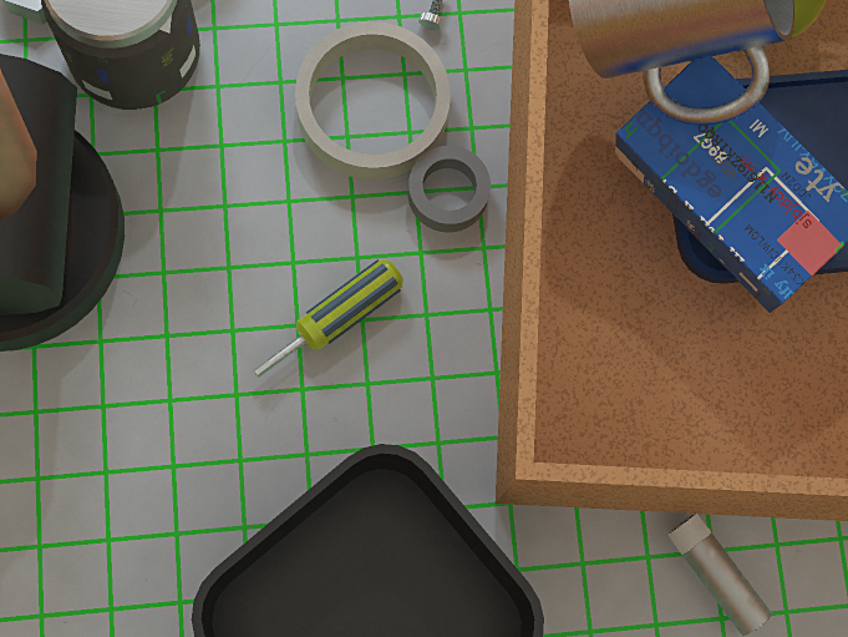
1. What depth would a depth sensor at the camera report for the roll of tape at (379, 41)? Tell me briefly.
Somewhere near 989 millimeters.
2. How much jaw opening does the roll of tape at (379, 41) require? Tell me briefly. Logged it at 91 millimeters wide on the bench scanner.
91 millimeters wide.
